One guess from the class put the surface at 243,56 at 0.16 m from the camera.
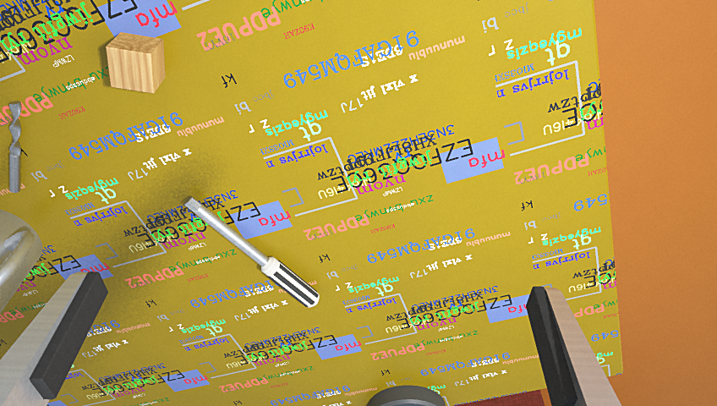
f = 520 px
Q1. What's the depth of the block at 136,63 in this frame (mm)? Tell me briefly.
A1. 322 mm, roughly.

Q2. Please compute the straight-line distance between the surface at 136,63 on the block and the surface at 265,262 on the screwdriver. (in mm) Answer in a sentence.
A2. That's roughly 192 mm.

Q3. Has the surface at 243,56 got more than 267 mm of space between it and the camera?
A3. yes

